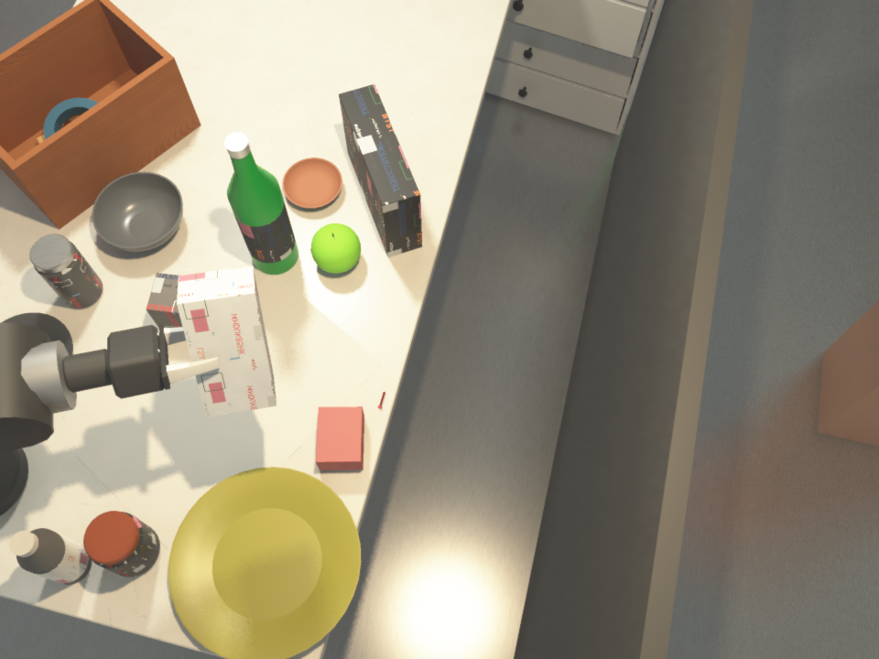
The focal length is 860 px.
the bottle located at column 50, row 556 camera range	109cm
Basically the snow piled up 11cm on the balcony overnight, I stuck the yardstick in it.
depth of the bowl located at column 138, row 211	143cm
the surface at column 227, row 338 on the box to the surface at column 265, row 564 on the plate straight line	38cm
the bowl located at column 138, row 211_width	14cm
